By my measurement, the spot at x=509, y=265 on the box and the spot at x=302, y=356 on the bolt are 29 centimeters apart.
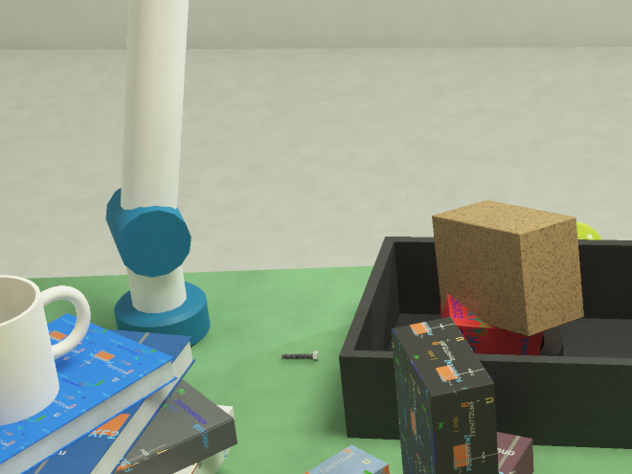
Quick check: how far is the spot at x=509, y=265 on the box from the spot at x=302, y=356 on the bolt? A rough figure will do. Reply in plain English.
Straight-line distance, the spot at x=509, y=265 on the box to the spot at x=302, y=356 on the bolt: 29 centimeters.
